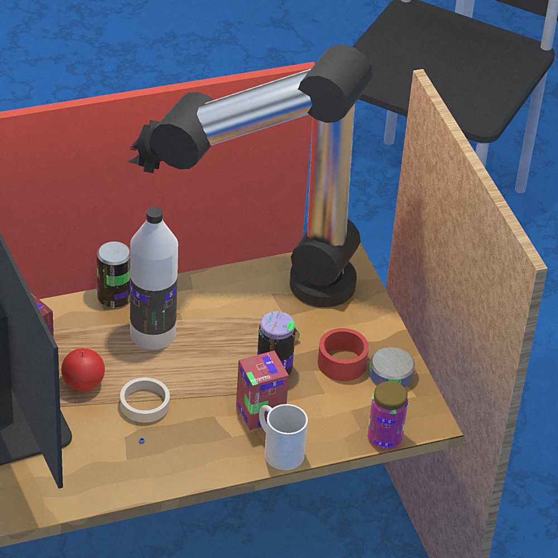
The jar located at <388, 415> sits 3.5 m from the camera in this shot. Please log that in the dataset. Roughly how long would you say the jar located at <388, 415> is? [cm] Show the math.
Distance from the camera = 350.0 cm, as given
Opposite edges: (383, 448), (392, 382)
Span in pixels = sqrt((392 - 383)^2 + (448 - 382)^2) = 67 px
Focal length: about 1930 px
True span = distance from the camera * span in pixels / focal length = 350.0 * 67 / 1930 = 12.2 cm
